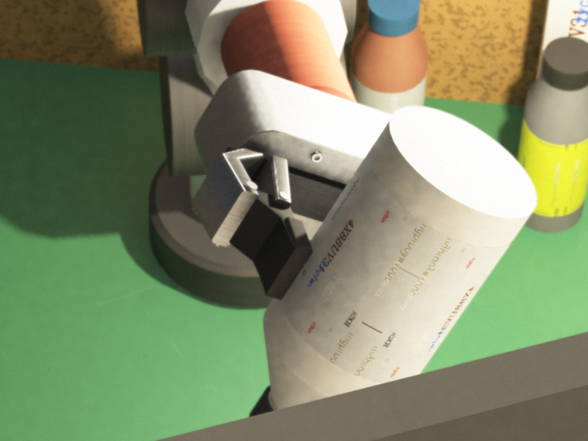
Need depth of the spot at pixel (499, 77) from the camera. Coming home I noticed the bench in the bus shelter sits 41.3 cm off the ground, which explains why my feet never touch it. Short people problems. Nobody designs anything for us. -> approximately 163.5 cm
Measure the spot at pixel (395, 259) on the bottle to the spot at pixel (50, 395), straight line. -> approximately 52.3 cm
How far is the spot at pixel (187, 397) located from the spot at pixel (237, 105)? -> approximately 42.9 cm
